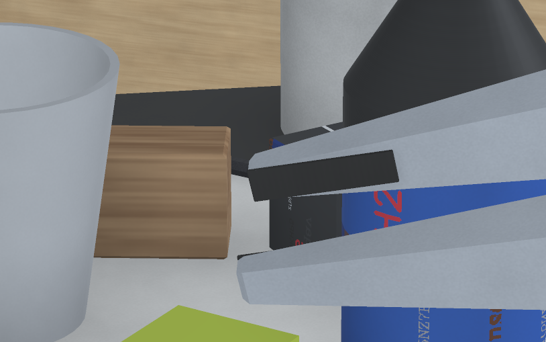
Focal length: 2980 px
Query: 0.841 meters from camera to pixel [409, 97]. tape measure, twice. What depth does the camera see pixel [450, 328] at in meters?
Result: Approximately 0.859 meters.
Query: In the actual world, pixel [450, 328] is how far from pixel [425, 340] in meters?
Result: Approximately 0.008 meters.
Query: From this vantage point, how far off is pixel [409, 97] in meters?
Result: 0.841 meters.
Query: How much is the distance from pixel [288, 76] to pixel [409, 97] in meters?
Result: Approximately 0.289 meters.
